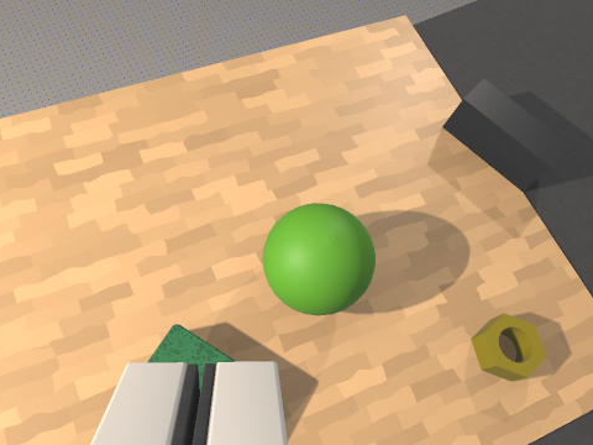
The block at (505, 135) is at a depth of 42.5 cm.
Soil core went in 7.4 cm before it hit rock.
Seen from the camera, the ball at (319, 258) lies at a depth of 31.7 cm.
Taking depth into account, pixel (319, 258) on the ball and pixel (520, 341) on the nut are 17.3 cm apart.
